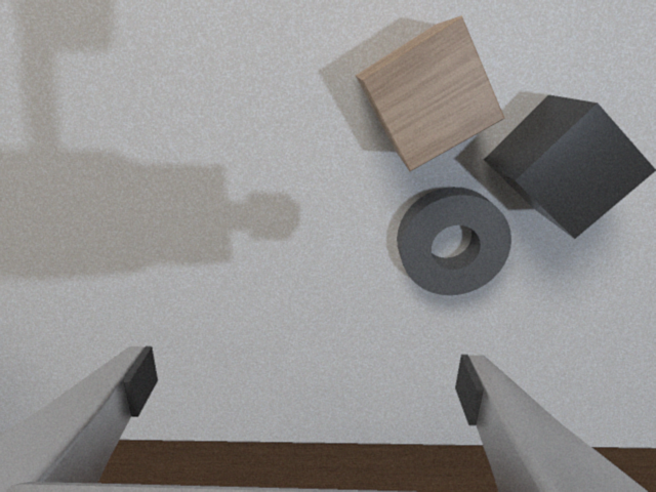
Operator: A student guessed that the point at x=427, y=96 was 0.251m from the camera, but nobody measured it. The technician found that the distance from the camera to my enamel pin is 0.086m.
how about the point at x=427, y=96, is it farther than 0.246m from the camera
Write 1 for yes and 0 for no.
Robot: 0
